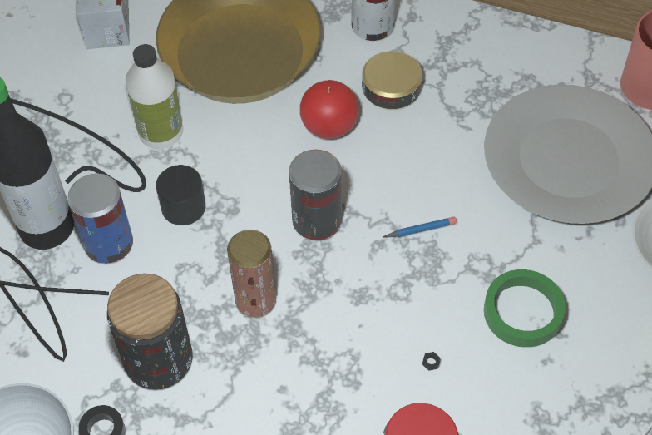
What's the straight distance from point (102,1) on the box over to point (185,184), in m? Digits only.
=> 0.34
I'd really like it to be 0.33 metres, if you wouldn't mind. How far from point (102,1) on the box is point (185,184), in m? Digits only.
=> 0.34
